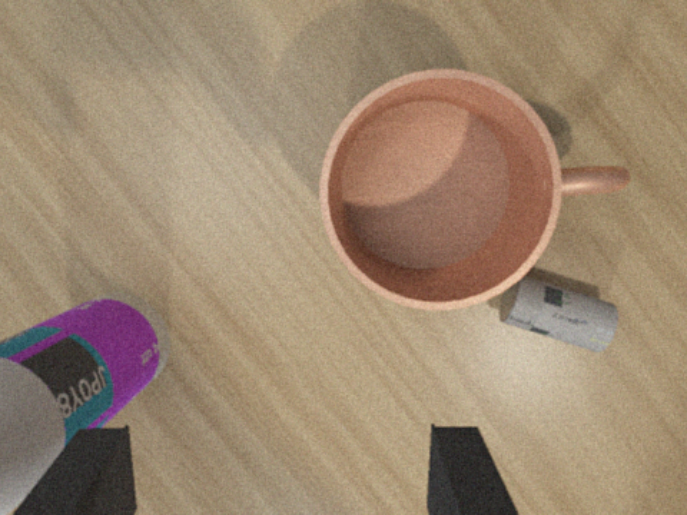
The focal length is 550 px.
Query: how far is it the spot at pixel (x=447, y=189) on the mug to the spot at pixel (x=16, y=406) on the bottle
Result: ~20.7cm
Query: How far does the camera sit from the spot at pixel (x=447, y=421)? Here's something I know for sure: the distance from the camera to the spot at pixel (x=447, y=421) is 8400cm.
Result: That 8400cm doesn't fit this picture. I'd estimate 30.5cm.
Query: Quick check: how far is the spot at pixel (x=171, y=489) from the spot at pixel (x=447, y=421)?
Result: ~16.6cm
